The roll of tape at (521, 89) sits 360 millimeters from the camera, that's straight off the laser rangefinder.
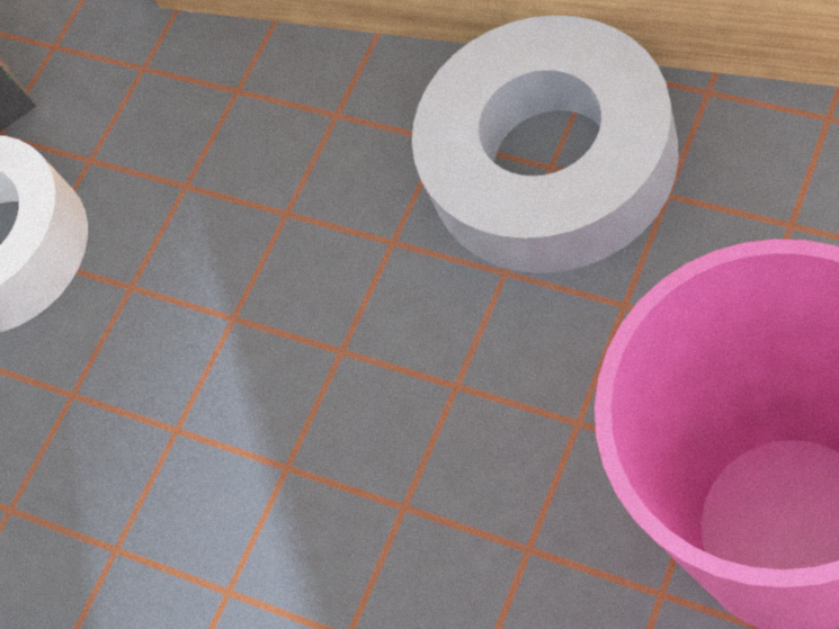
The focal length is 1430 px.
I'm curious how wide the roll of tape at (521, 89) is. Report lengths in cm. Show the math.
Distance from the camera ≈ 36.0 cm (given)
Edge pixels: (432, 202), (666, 85)
Size in pixels = √((666 - 432)² + (202 - 85)²) = 262 px
True size = distance from the camera × size in pixels / focal length = 36.0 × 262 / 1430 = 6.6 cm
